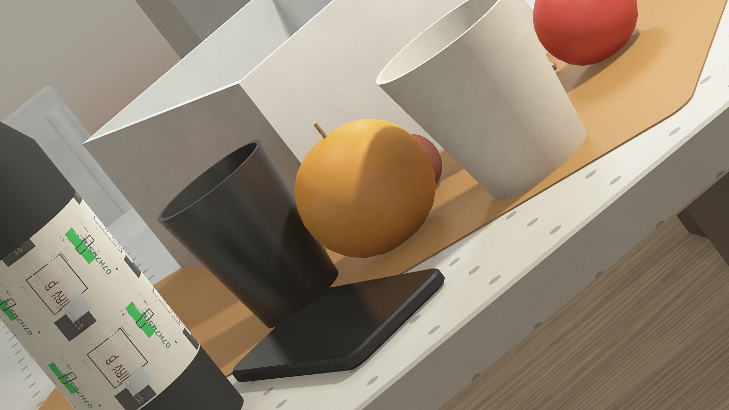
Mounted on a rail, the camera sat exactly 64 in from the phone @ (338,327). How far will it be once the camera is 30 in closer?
34 in
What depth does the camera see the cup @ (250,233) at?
approx. 69.2 in
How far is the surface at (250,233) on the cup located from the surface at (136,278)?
approx. 5.8 in
